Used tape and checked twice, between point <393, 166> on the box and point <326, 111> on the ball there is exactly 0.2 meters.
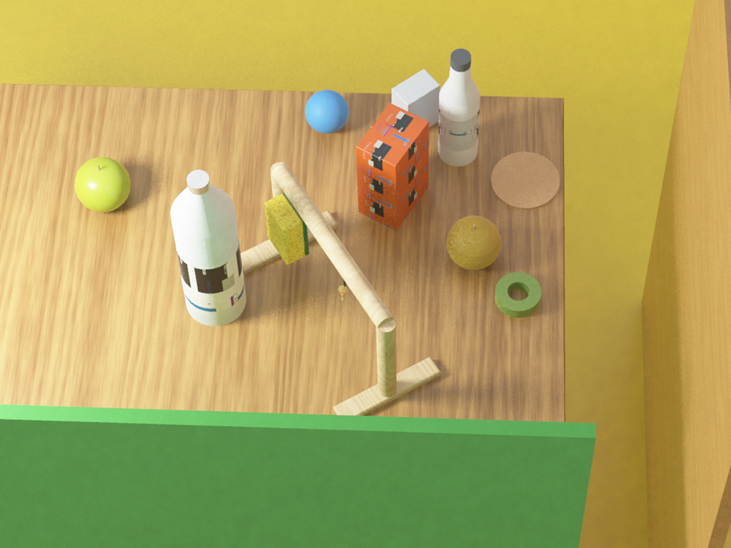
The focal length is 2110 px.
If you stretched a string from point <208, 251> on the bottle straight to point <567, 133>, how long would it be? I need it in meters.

1.1 meters

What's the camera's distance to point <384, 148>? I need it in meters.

2.6 meters

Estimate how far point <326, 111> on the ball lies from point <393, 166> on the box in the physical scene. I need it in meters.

0.2 meters

